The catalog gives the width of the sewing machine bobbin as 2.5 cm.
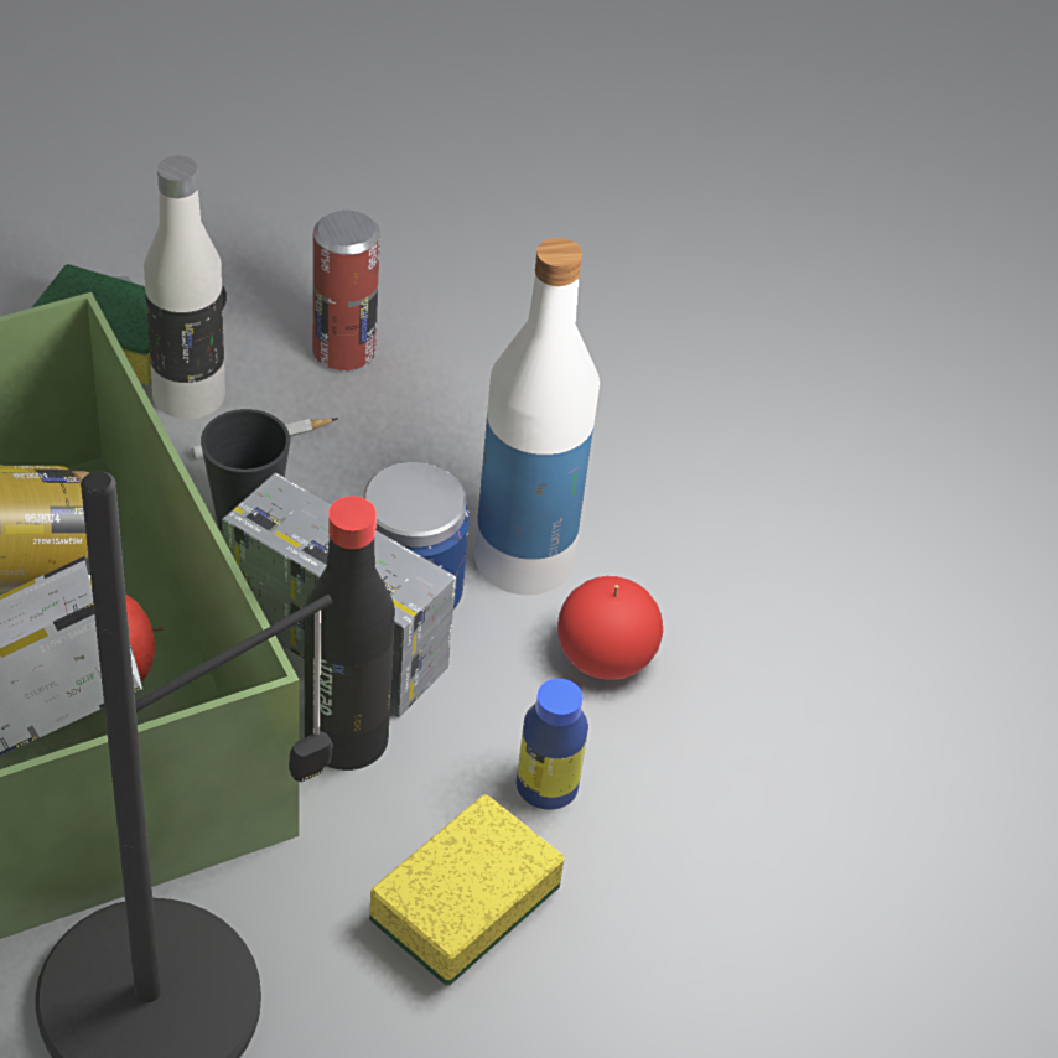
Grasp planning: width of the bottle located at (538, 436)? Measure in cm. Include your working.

Distance from the camera ~ 149.7 cm
Endpoints: (487, 409), (593, 422)
Span in pixels = sqrt((593 - 487)**2 + (422 - 409)**2) = 107 px
Focal length ~ 2140 px
Real span = distance from the camera * span in pixels / focal length = 149.7 * 107 / 2140 = 7.5 cm
